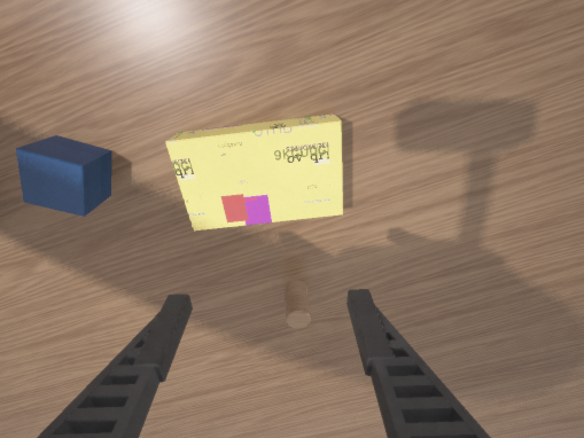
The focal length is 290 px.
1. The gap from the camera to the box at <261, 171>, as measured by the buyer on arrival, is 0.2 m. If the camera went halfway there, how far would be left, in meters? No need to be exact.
0.1 m
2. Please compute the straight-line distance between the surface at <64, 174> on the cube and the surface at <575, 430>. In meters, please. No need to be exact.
about 0.74 m
